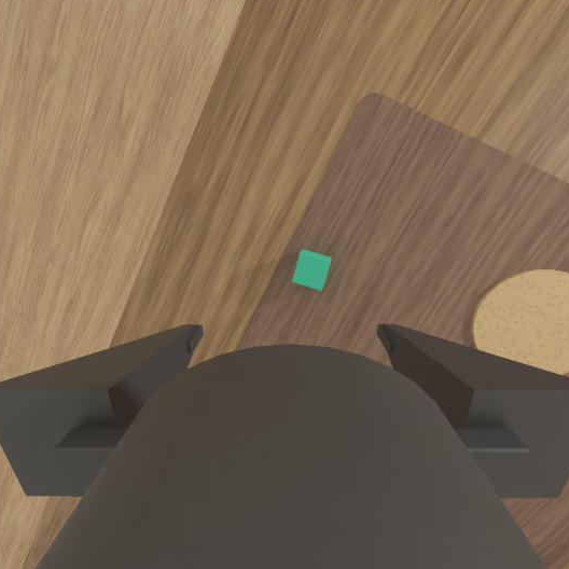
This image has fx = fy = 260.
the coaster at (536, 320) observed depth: 225 millimeters.
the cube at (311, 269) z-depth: 227 millimeters.
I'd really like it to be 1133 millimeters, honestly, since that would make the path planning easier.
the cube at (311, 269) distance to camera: 227 millimeters.
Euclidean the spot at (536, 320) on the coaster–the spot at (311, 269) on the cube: 197 millimeters.
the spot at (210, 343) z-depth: 294 millimeters.
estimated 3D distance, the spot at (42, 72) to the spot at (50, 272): 812 millimeters.
